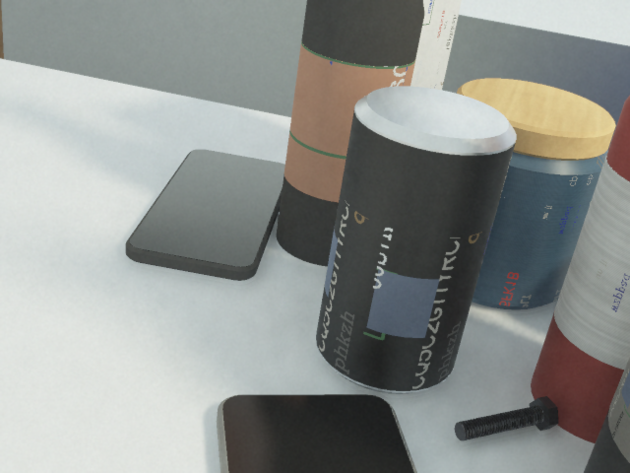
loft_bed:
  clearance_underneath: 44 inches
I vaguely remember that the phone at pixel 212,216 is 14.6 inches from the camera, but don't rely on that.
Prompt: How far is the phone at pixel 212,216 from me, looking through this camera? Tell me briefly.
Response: The depth is 18.2 inches.

